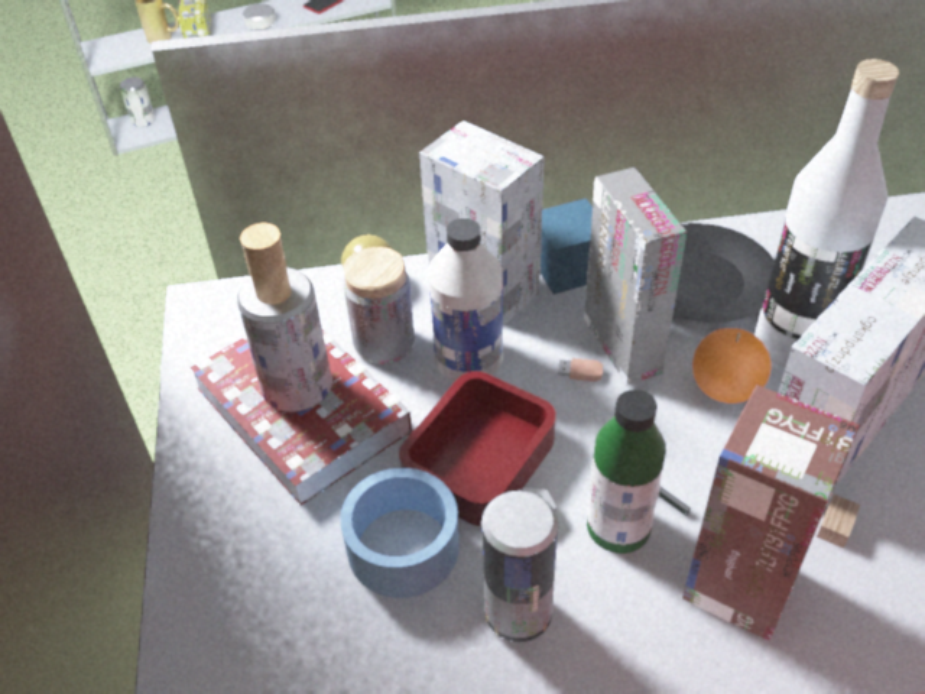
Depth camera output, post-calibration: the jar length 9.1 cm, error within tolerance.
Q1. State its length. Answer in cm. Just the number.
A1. 9.1

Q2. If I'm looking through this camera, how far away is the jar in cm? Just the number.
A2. 71.8

